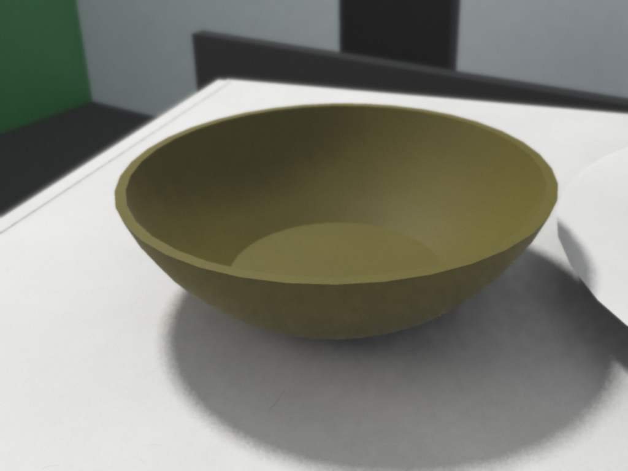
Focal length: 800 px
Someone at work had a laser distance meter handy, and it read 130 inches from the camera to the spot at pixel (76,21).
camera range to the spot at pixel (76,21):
130 inches
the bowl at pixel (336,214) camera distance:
8.8 inches
